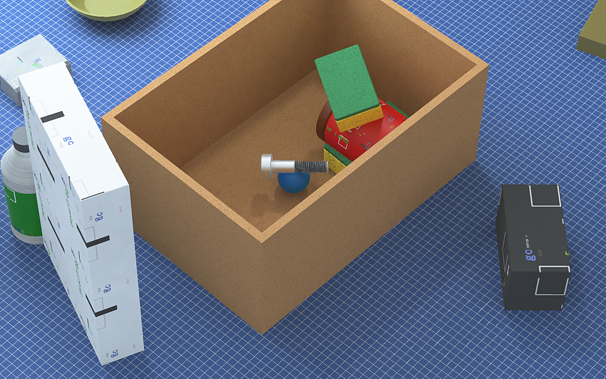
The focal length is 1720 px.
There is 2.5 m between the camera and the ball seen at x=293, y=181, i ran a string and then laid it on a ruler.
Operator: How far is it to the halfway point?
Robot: Going by the figure you gave, it's 1.25 m.
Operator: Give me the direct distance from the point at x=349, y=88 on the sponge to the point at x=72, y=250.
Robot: I get 0.48 m.
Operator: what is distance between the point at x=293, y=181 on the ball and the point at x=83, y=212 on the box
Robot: It comes to 0.49 m.
